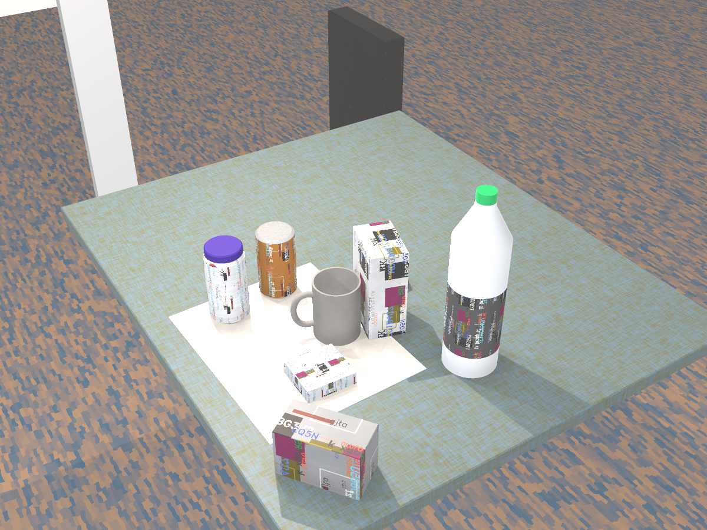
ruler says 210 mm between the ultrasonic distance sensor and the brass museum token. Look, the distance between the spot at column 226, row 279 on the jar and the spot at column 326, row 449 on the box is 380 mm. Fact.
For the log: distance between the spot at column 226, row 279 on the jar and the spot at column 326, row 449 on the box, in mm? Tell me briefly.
Using the given value, 380 mm.
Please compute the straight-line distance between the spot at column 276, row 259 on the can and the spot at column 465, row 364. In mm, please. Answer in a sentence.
It comes to 359 mm.
